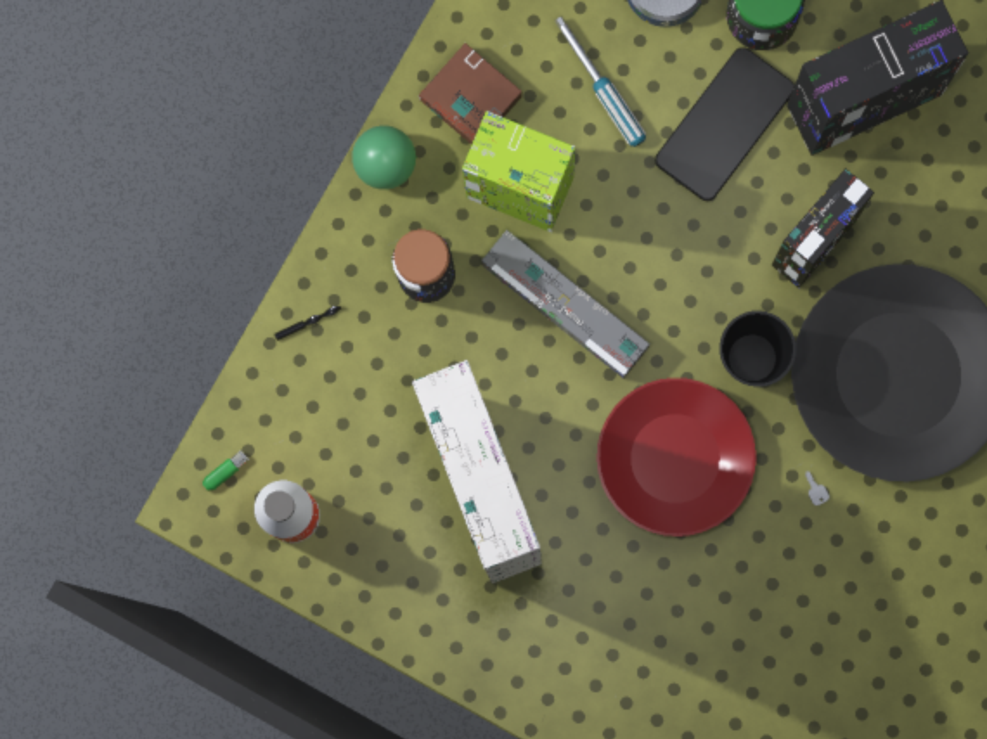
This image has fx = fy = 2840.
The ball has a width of 0.2 ft.
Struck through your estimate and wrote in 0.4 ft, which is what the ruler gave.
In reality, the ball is 0.4 ft wide.
